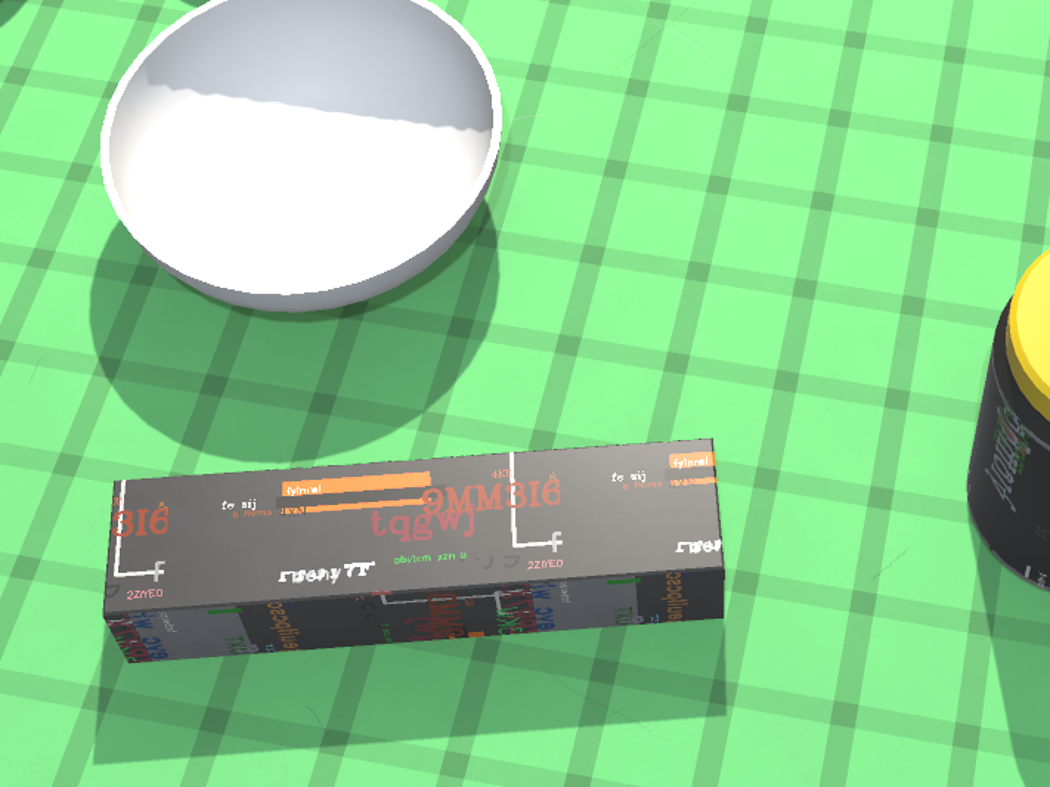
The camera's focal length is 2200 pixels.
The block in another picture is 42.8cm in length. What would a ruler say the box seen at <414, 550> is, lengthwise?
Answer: approximately 19.5cm
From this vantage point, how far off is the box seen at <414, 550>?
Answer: approximately 70.4cm
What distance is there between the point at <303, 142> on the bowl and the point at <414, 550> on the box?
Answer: approximately 20.1cm
